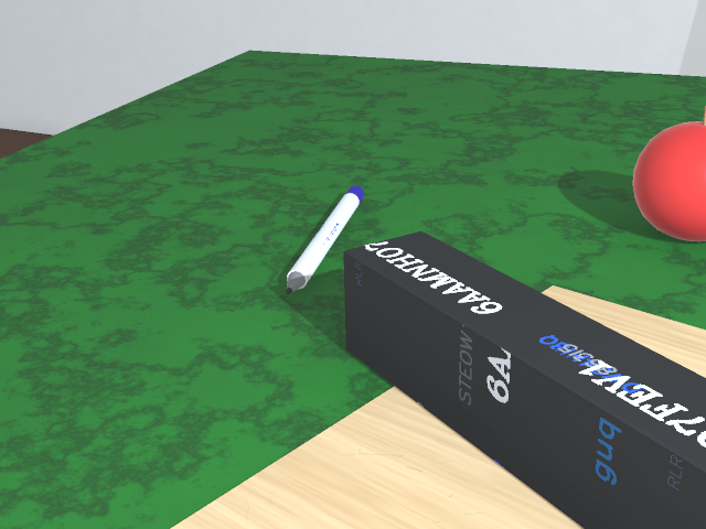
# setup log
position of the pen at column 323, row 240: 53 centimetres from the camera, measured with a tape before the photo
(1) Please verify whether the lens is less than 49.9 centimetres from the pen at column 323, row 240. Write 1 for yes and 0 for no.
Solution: 0
